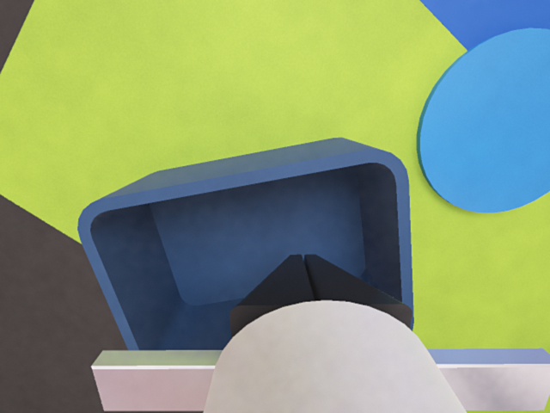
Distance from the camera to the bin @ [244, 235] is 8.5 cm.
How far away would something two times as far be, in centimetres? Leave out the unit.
17
